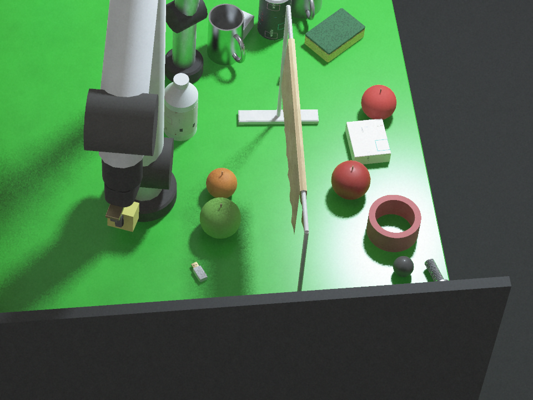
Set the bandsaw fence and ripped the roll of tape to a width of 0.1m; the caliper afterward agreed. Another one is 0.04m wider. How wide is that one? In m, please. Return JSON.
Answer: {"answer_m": 0.14}
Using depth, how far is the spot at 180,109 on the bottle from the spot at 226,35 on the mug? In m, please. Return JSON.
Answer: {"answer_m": 0.22}
